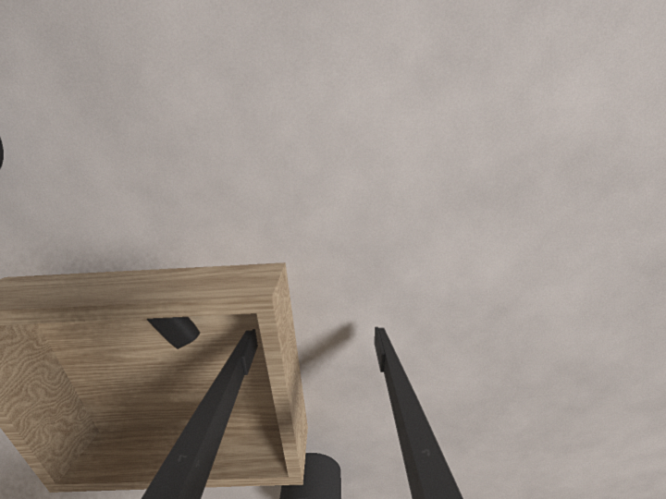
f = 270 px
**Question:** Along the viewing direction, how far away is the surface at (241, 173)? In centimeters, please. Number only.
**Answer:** 13.1

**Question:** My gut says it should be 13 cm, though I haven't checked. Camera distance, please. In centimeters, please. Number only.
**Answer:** 13.1

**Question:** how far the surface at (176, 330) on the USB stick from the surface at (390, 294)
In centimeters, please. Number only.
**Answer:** 12.3

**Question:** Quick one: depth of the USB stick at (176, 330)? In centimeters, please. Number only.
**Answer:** 15

